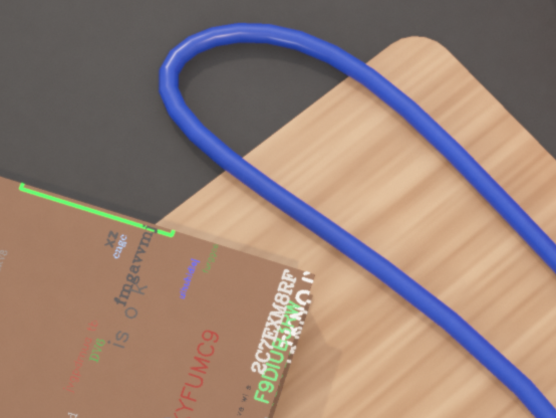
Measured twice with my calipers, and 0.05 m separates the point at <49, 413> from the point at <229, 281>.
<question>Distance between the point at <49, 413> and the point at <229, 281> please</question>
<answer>0.05 m.</answer>
